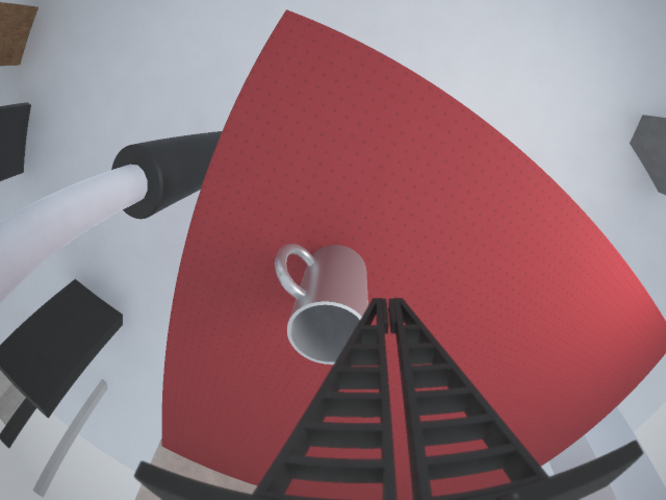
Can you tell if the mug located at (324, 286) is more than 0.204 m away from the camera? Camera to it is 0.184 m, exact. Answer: no
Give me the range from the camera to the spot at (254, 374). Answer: ~0.321 m
